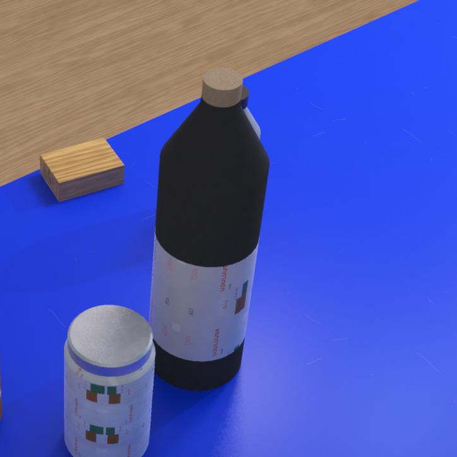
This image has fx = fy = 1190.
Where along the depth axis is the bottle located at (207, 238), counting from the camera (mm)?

Its depth is about 956 millimetres.

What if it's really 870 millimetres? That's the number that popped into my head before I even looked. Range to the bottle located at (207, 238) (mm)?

It's roughly 956 millimetres from the lens.

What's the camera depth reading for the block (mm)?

About 1274 millimetres from the camera.

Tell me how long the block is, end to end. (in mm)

83 millimetres.

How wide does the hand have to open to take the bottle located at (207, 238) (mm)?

Roughly 86 millimetres.

